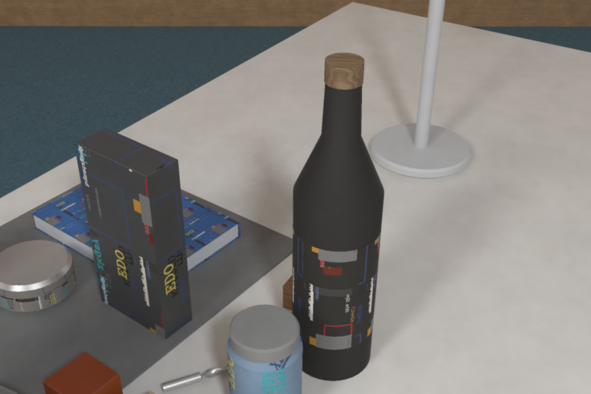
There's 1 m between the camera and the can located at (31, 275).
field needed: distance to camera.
1 m

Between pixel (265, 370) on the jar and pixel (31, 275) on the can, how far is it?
approx. 0.393 m

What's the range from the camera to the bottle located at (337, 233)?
approx. 0.796 m

